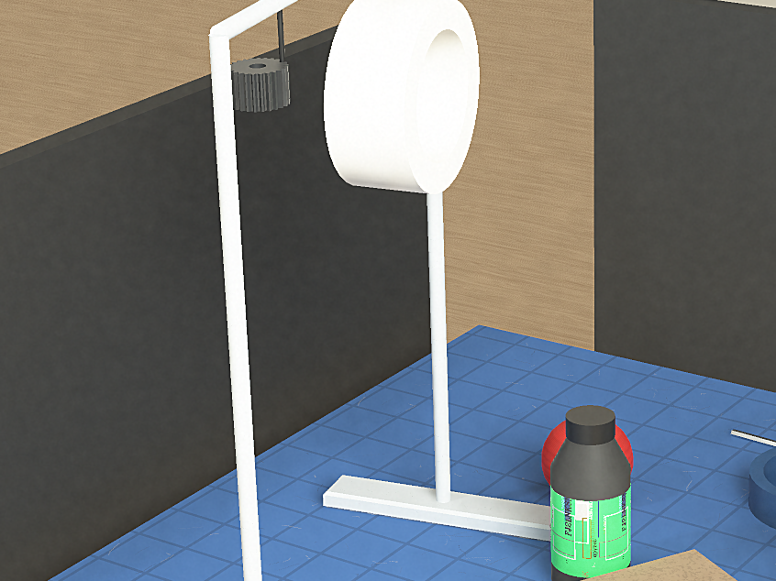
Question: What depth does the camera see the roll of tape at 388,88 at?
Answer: 1.28 metres

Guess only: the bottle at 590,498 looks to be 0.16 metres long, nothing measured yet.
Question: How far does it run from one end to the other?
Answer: 0.1 metres

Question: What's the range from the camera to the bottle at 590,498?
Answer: 1.41 metres

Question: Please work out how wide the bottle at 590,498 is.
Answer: 0.05 metres

